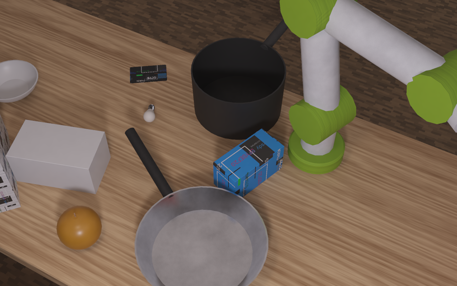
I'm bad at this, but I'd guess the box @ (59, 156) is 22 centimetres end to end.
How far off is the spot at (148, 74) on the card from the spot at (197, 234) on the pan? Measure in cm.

45.4 centimetres

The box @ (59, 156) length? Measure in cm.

19 centimetres

